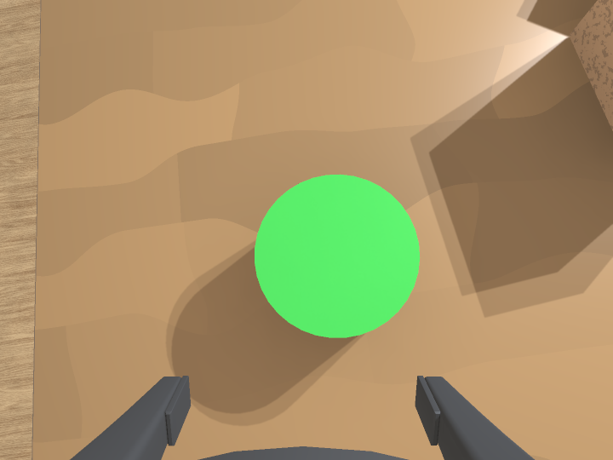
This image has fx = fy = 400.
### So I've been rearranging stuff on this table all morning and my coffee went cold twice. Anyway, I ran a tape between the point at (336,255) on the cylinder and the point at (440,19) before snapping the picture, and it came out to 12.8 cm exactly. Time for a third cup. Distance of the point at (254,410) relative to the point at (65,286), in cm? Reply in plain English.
I get 9.7 cm.

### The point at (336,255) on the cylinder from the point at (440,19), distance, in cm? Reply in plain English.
I'll go with the given 12.8 cm.

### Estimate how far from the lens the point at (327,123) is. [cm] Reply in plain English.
Depth: 17.8 cm.

